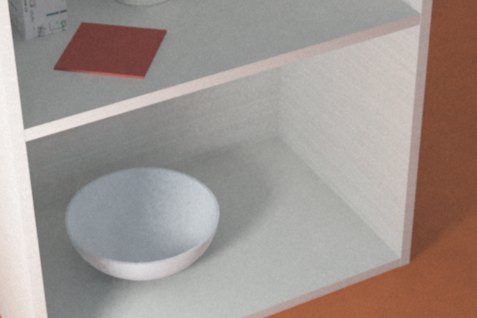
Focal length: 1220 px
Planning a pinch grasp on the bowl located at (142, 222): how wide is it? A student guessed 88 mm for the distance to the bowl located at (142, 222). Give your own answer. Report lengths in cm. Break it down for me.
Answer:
Distance ≈ 126.7 cm
Opposite edges: (65, 223), (217, 223)
Size in pixels = 217 - 65 = 152 px
Actual size = distance * size in pixels / focal length = 126.7 * 152 / 1220 = 15.8 cm
